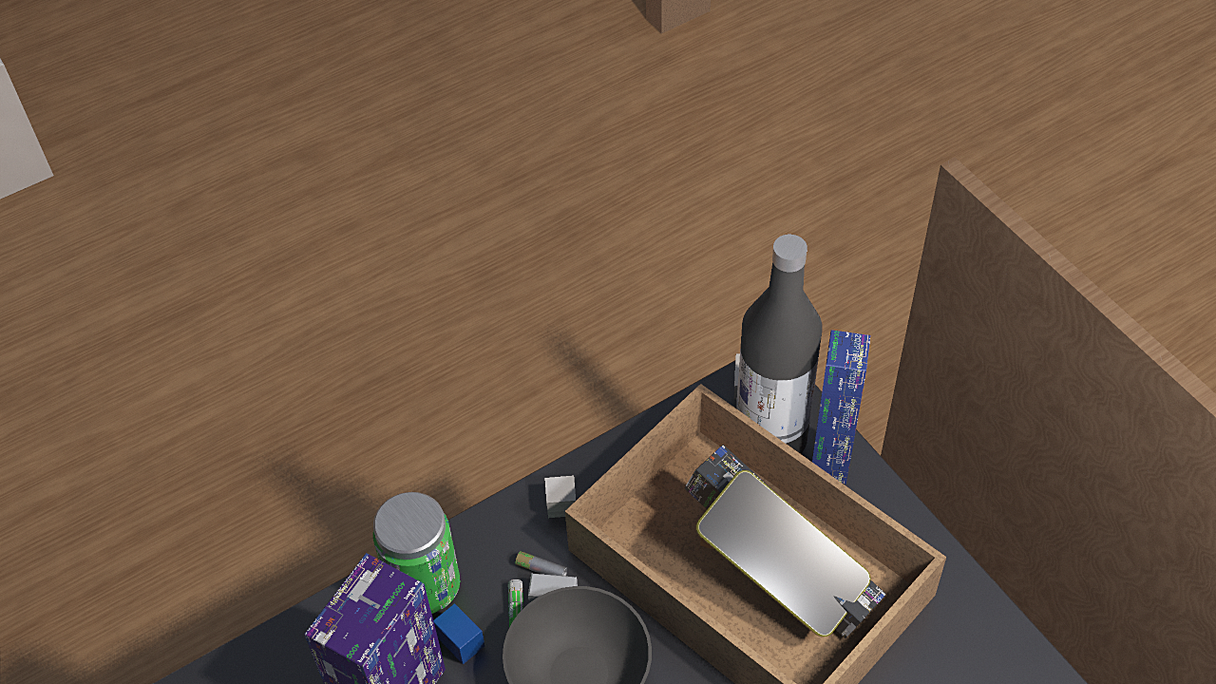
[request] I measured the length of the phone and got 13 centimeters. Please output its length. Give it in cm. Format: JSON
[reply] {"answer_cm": 13}
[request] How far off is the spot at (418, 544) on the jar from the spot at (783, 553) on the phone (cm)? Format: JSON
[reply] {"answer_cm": 31}
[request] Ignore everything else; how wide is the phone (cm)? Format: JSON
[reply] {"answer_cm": 7}
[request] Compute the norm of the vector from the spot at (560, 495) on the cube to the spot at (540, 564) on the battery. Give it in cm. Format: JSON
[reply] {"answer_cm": 7}
